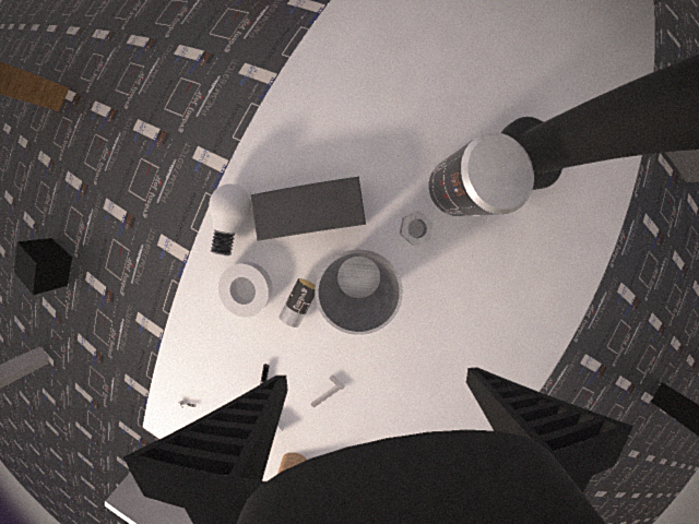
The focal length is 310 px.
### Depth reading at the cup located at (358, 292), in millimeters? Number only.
347

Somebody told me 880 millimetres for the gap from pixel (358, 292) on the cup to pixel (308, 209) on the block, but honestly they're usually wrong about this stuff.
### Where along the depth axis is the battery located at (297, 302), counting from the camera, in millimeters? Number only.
328

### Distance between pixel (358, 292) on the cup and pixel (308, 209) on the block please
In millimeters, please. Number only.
109

